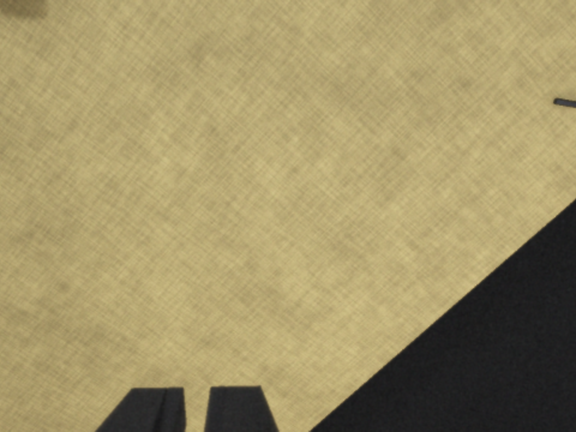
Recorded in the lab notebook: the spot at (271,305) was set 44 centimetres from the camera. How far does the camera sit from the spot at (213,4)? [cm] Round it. Roughly 35 centimetres.
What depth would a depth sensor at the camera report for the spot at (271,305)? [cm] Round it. 44 centimetres.
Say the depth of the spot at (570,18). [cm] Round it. Roughly 37 centimetres.
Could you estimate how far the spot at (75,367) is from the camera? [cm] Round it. Roughly 45 centimetres.
